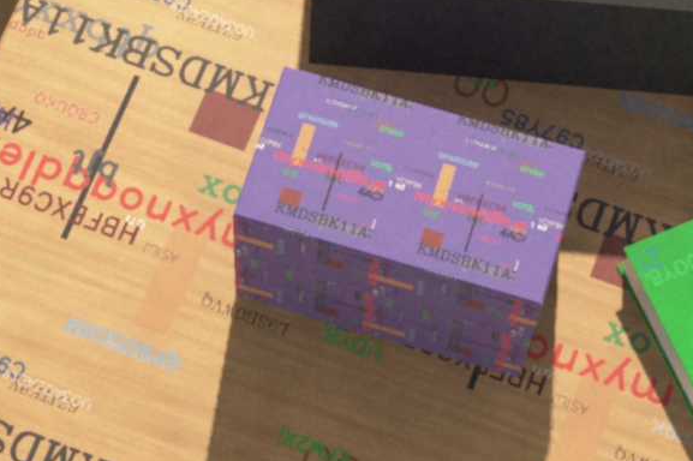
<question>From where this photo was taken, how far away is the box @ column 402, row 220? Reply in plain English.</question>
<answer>868 mm, roughly.</answer>
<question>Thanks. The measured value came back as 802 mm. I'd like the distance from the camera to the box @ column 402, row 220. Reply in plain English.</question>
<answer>802 mm.</answer>
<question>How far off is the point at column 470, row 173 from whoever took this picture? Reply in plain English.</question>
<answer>It's 809 mm away.</answer>
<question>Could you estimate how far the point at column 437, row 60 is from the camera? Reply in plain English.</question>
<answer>That's 898 mm.</answer>
